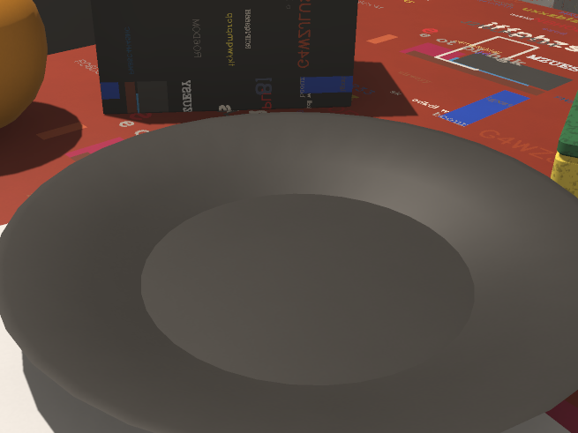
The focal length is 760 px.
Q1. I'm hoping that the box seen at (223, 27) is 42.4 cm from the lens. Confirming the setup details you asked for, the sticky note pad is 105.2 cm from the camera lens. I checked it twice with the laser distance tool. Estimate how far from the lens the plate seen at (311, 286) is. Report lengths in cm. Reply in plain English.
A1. The z-distance from the camera to the plate seen at (311, 286) is 22.2 cm.

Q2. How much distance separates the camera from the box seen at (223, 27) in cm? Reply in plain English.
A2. Measured from the camera, the box seen at (223, 27) is 33 cm away.

